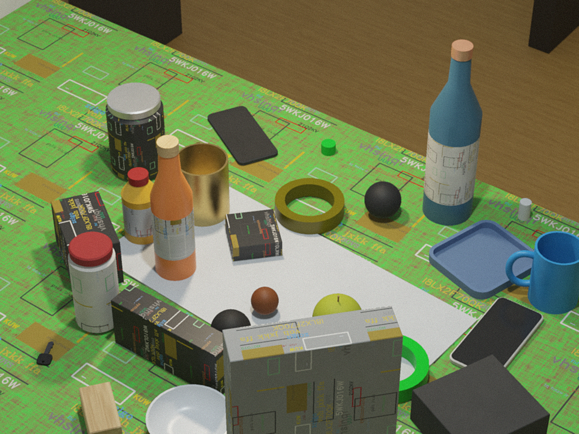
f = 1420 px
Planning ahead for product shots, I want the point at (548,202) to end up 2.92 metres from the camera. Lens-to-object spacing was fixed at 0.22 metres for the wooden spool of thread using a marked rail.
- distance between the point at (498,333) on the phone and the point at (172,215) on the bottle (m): 0.48
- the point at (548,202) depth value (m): 3.57
